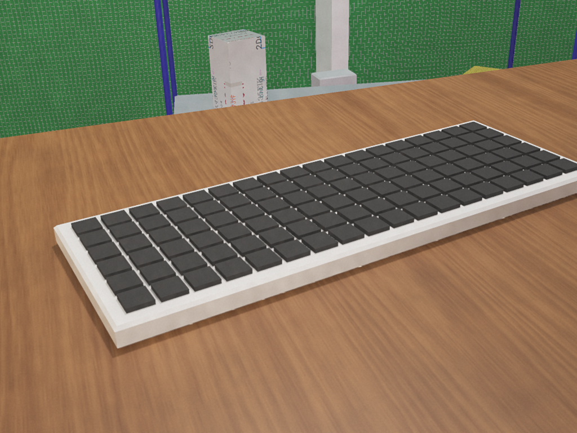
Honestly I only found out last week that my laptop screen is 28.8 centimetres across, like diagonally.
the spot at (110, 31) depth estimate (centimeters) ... 245.7
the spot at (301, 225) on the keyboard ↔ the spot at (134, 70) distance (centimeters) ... 223.4
